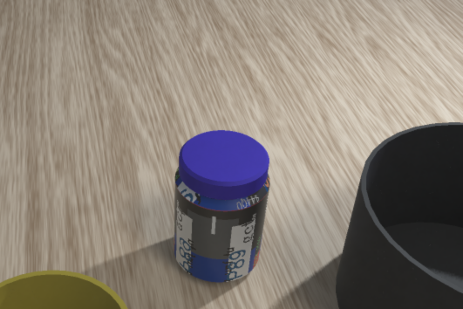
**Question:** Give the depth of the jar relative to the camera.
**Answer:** 37.4 centimeters.

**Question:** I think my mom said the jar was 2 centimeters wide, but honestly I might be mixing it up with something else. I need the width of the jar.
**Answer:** 6 centimeters.

